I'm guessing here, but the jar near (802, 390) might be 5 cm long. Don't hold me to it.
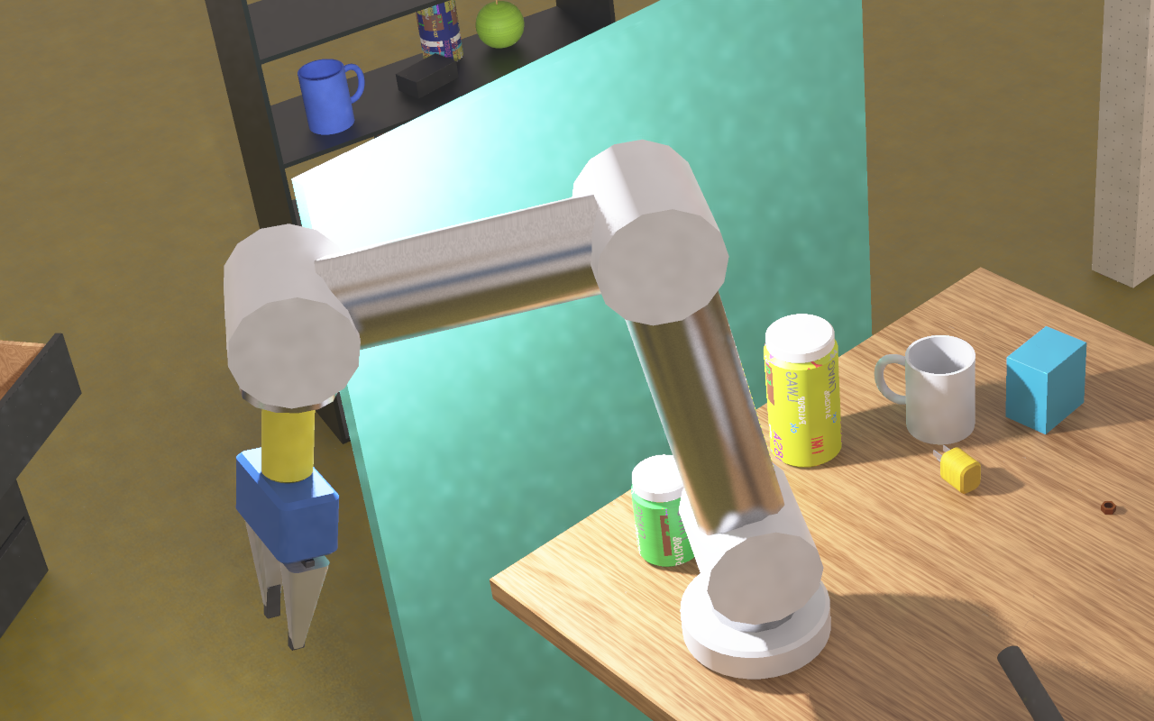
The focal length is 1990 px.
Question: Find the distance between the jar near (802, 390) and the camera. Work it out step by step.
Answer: Real size ≈ 16.1 cm
Edge pixels: (798, 315), (808, 467)
Size in the image = √((808 - 798)² + (467 - 315)²) = 152 px
Distance from the camera = focal length × real size / size in the image = 1990 × 16.1 / 152 = 210.8 cm
